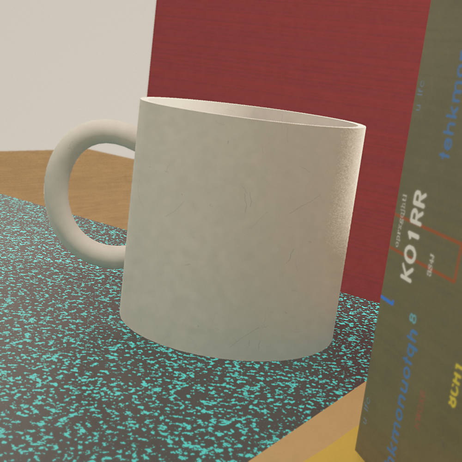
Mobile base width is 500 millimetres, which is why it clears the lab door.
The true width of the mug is 125 millimetres.
